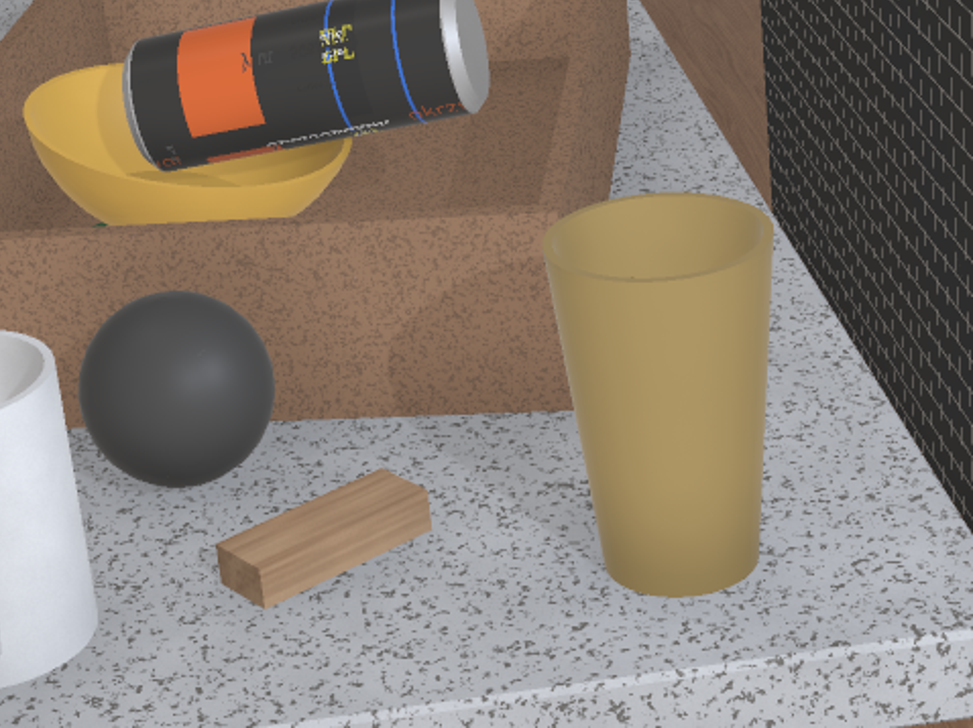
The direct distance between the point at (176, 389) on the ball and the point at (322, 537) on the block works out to 7.5 cm.
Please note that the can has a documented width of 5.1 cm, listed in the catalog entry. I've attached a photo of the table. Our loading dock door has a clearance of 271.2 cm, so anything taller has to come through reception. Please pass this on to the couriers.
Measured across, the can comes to 5.1 cm.
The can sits 99.8 cm from the camera.
